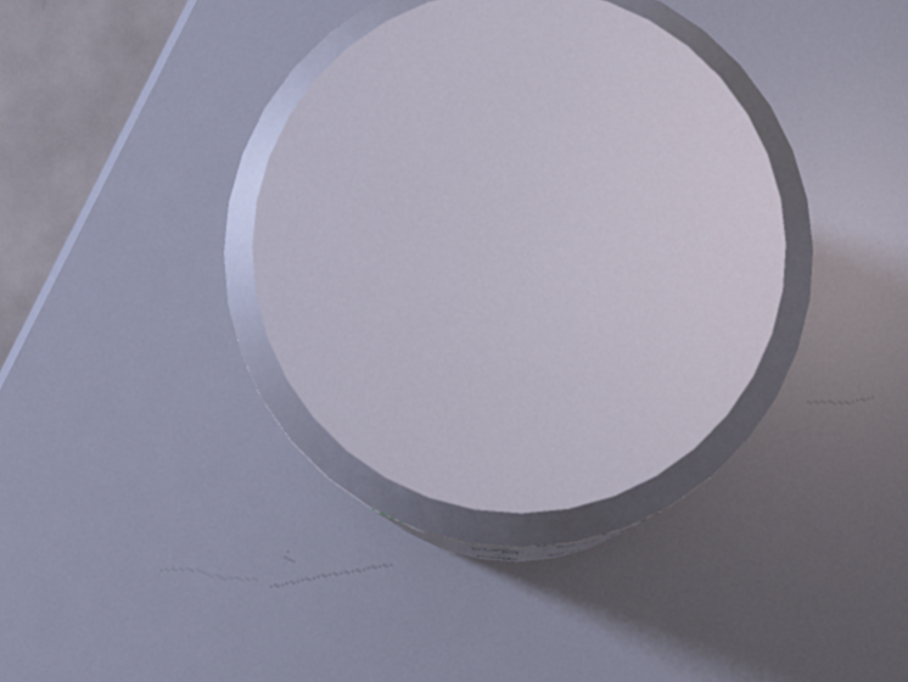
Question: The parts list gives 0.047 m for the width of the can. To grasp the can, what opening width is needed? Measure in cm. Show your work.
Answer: Real size = 4.7 cm (your figure)
So the width is 4.7 cm.
